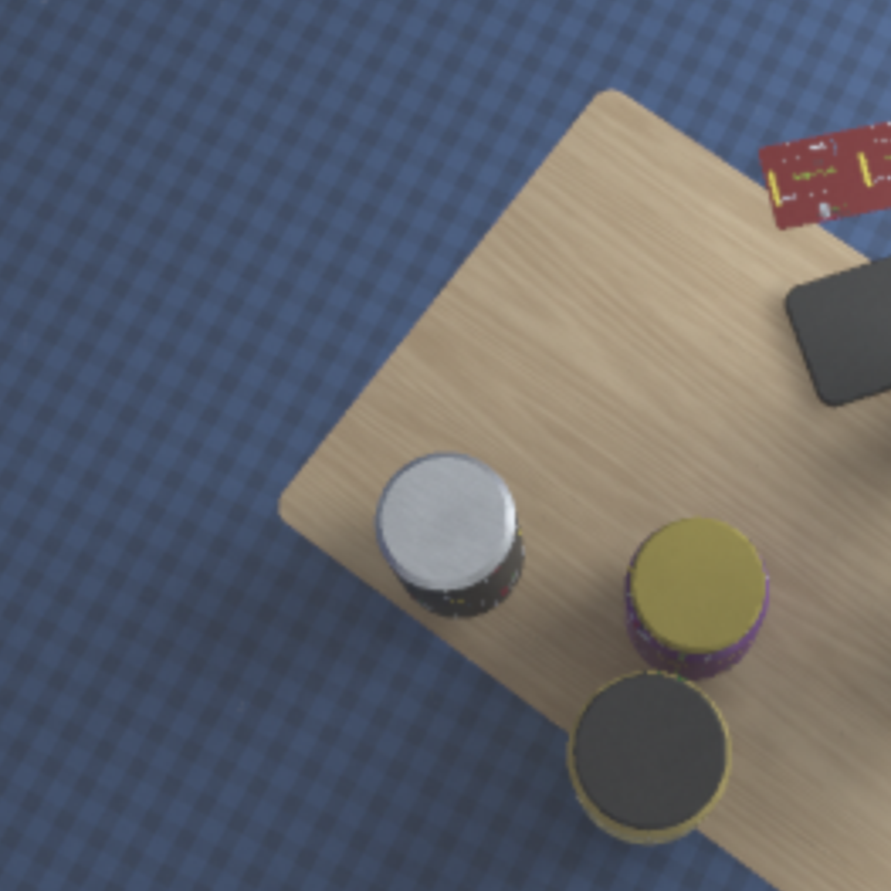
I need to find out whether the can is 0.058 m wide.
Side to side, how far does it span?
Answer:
Edge to edge, the can spans 0.07 m.
